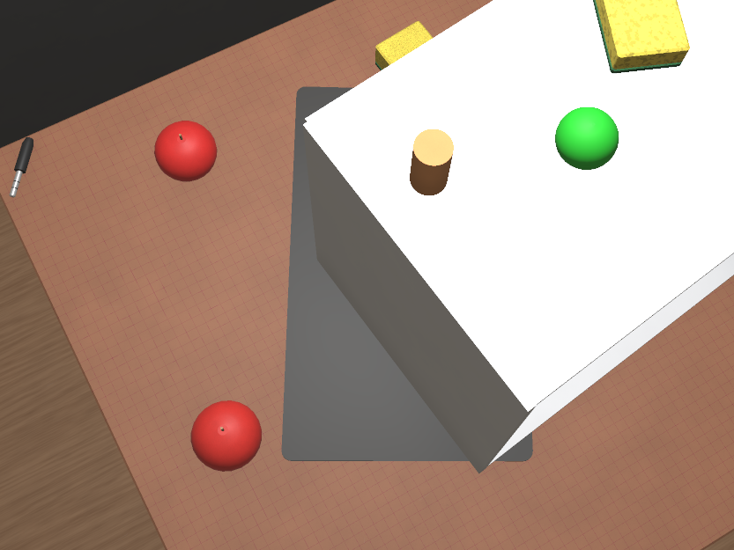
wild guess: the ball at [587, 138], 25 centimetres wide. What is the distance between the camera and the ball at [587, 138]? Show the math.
Real size: about 4.7 cm
Edges: (555, 138), (618, 138)
Size in pixels = 618 - 555 = 63 px
Focal length: about 1060 px
Distance = focal length * real size / size in pixels = 1060 * 4.7 / 63 = 79.1 cm
